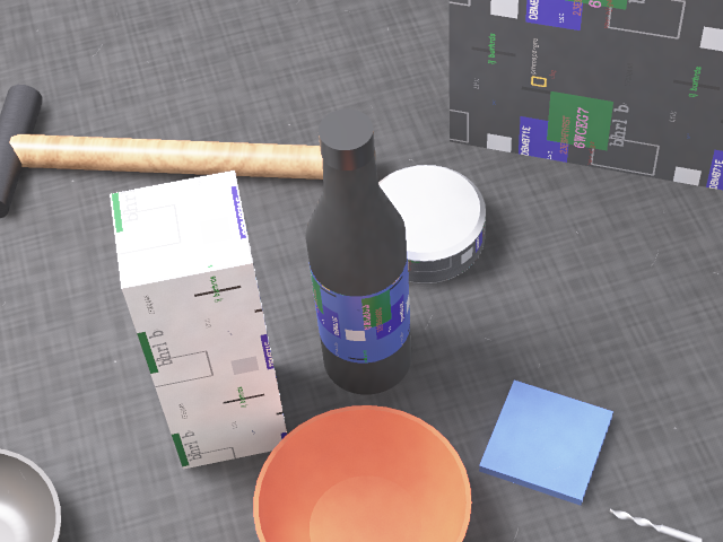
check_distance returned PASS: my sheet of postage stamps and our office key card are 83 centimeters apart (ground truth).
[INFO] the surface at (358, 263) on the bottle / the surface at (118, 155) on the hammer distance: 30 centimeters
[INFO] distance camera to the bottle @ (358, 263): 81 centimeters
